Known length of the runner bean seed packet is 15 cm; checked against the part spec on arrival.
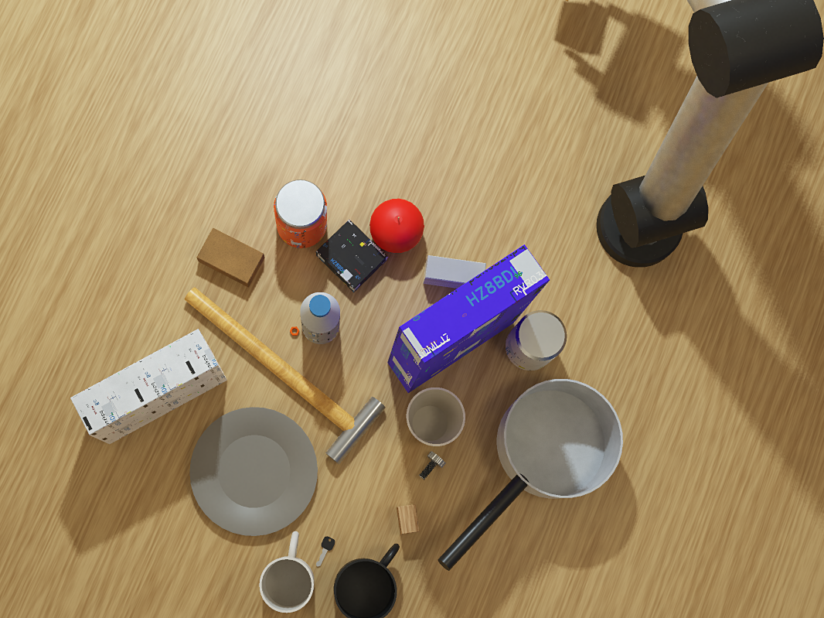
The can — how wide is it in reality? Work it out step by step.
Depth: about 173.0 cm
Edges: (517, 322), (553, 358)
Apparent size = sqrt((553 - 517)^2 + (358 - 322)^2) = 51 px
Focal length: about 1200 px
True size = depth * apparent size / focal length = 173.0 * 51 / 1200 = 7.4 cm
